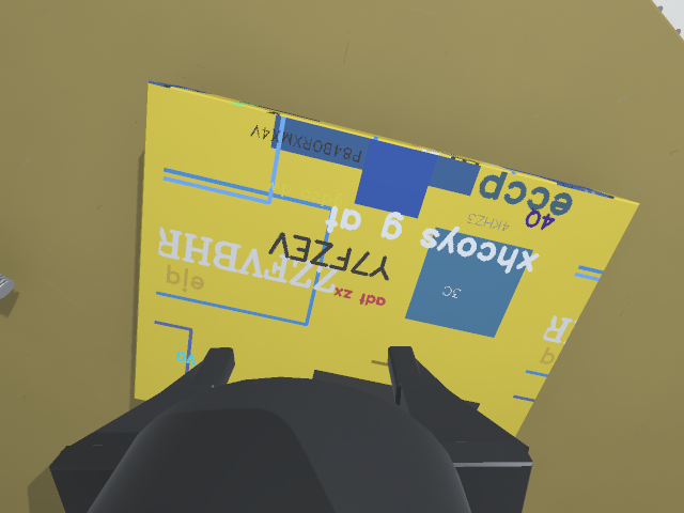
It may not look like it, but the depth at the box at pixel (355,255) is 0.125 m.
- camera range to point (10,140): 0.136 m
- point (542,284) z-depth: 0.128 m
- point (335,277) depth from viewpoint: 0.128 m
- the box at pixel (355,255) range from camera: 0.125 m
